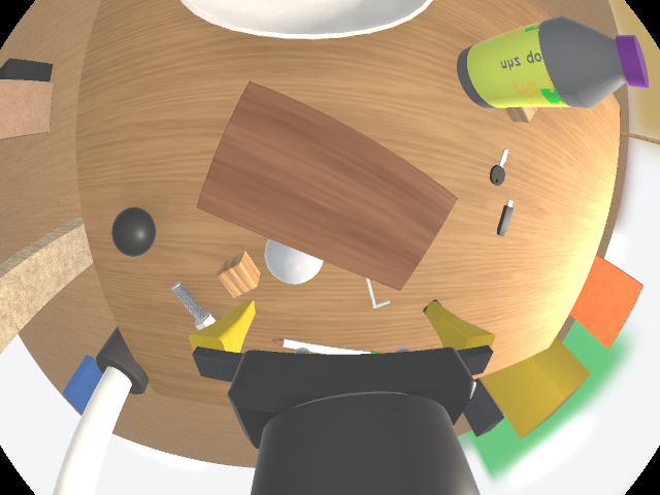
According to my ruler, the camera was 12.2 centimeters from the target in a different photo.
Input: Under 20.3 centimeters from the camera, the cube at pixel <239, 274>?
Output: Yep
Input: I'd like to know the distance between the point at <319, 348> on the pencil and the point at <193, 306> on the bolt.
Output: Approximately 13.1 centimeters
